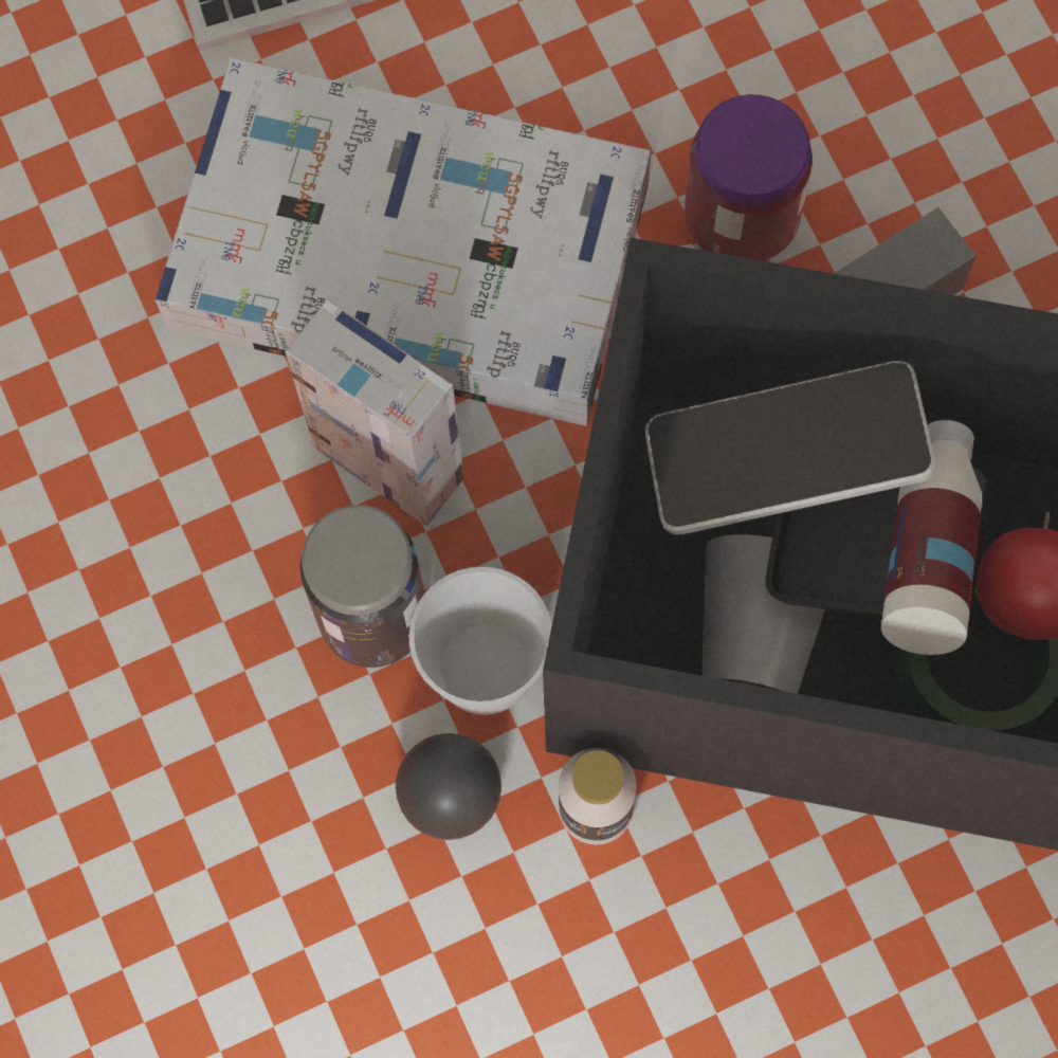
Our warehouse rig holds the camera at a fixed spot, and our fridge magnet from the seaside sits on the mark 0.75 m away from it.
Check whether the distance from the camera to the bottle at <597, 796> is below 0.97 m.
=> No
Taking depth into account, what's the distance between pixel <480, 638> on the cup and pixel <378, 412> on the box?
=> 0.21 m
